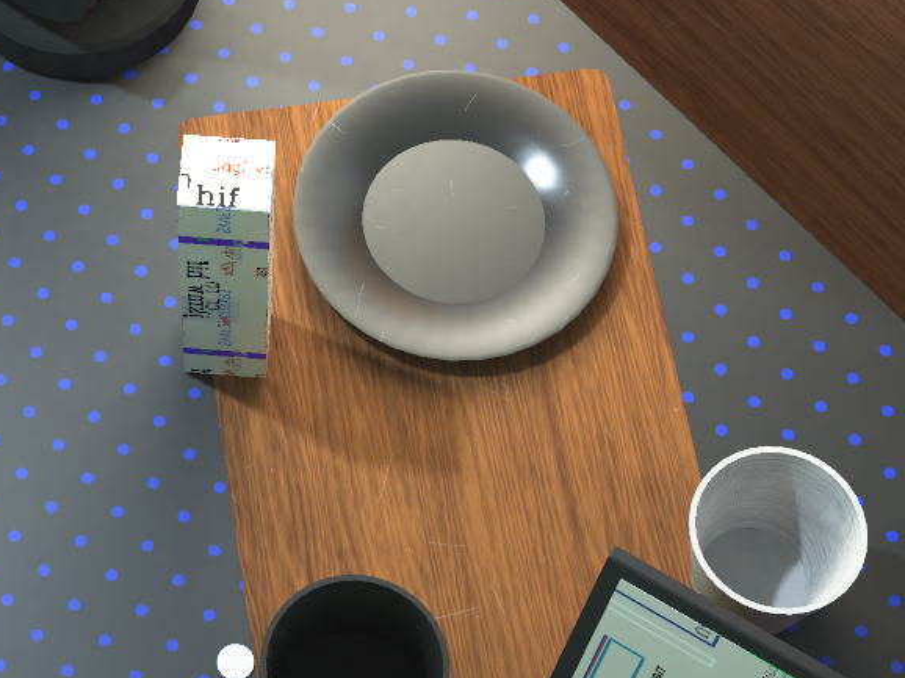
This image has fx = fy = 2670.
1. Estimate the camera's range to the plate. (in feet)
4.8 ft
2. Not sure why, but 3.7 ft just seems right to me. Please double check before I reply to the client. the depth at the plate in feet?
4.8 ft
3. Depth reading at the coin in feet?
4.5 ft
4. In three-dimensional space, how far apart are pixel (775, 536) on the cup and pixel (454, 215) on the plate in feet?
0.8 ft
